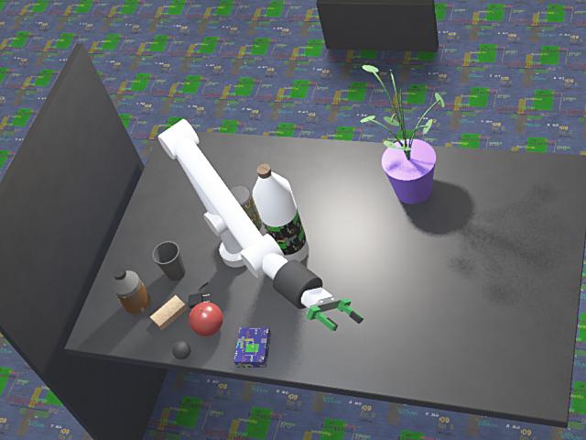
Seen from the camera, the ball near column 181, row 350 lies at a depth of 2.1 meters.
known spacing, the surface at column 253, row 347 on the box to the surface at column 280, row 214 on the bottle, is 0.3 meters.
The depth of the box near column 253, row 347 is 2.1 meters.
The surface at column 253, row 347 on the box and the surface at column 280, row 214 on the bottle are 0.3 meters apart.
